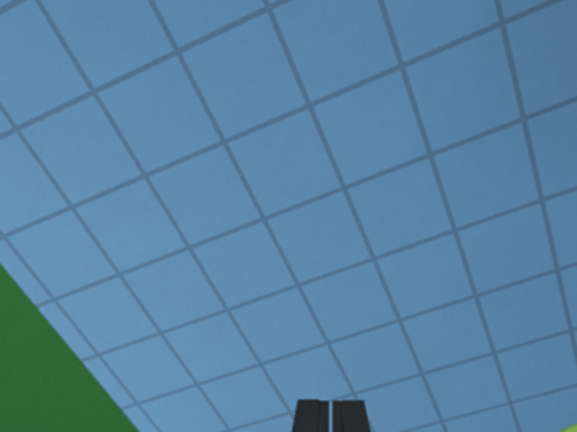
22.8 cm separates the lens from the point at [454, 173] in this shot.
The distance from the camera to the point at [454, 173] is 22.8 cm.
